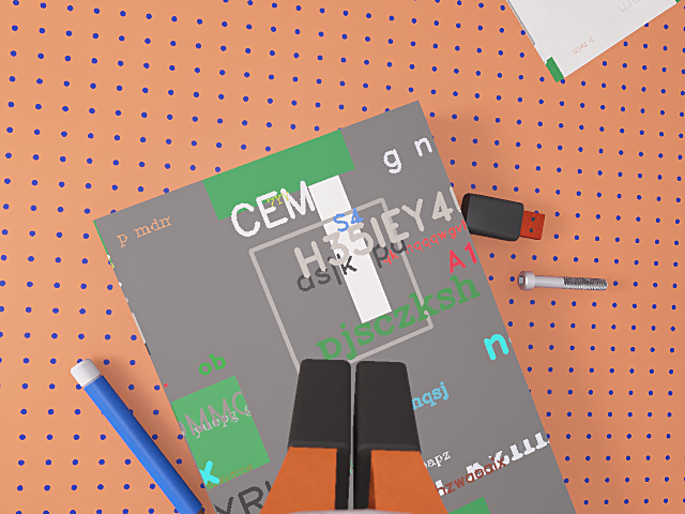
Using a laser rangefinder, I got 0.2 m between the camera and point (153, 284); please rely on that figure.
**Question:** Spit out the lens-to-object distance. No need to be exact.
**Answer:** 0.2 m

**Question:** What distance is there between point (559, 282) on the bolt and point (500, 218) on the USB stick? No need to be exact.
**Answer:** 0.04 m

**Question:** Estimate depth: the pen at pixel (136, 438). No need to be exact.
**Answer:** 0.21 m

